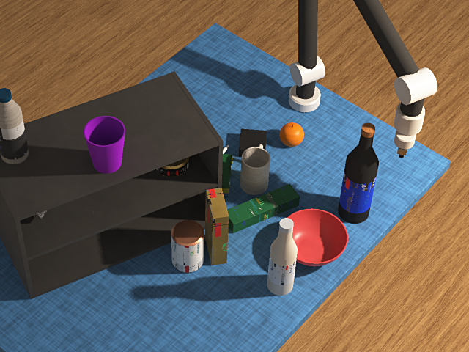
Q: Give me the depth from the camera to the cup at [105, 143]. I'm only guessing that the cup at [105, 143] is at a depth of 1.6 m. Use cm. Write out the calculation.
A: True size: about 7.4 cm
Edges: (87, 144), (123, 144)
Size in the image = 123 - 87 = 36 px
Focal length: about 1110 px
Distance = focal length * true size / size in the image = 1110 * 7.4 / 36 = 228.2 cm
